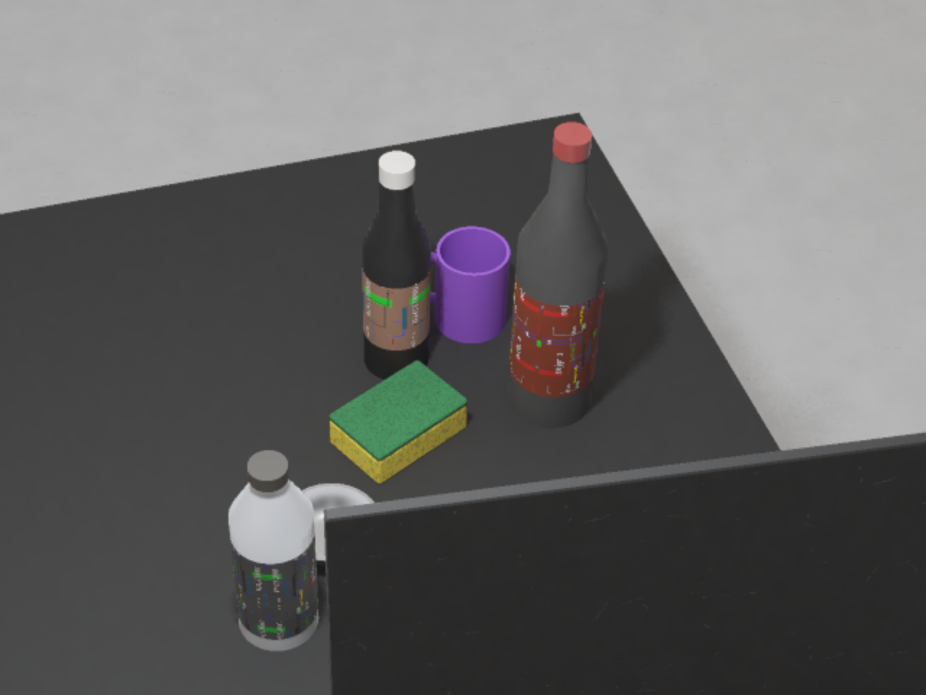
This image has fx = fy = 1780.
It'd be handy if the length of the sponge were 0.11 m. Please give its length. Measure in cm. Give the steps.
Distance from the camera ≈ 155.6 cm
Edges: (346, 454), (449, 386)
Span in pixels = √((449 - 346)² + (454 - 386)²) = 123 px
Actual span = distance from the camera · span in pixels / focal length = 155.6 · 123 / 1780 = 10.8 cm
